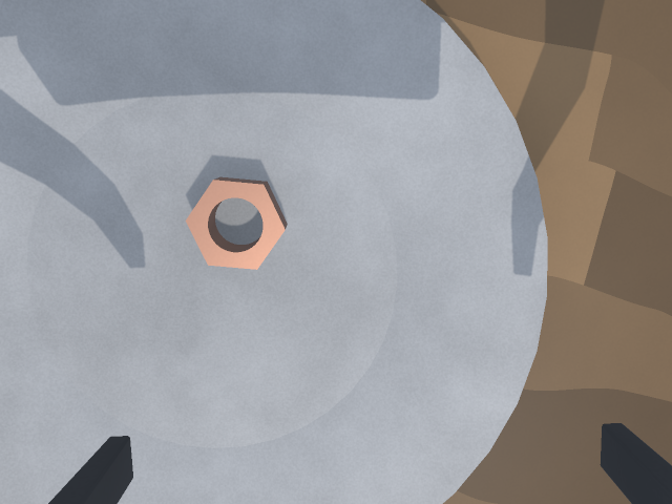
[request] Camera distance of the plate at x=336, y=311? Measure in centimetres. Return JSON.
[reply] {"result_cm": 21.2}
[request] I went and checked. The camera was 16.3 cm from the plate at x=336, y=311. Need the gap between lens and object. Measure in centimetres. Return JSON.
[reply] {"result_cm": 16.3}
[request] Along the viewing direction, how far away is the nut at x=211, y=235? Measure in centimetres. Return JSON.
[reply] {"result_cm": 14.9}
